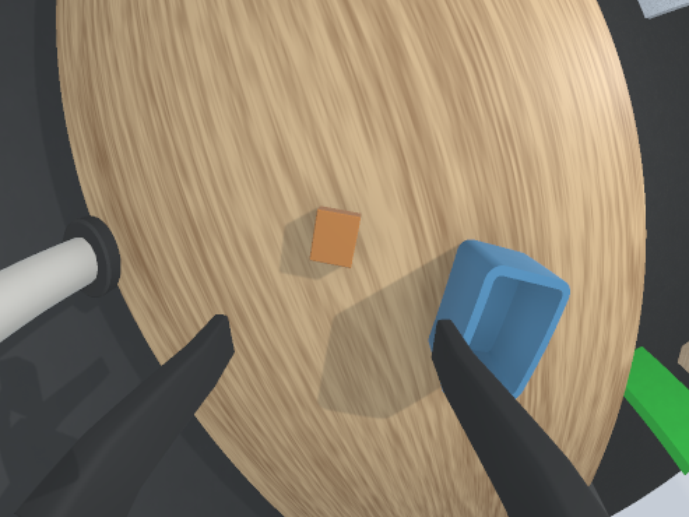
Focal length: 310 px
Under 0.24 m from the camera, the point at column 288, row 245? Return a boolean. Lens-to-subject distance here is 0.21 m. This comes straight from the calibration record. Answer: true
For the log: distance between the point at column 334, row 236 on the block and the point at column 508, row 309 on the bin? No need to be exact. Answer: 0.14 m
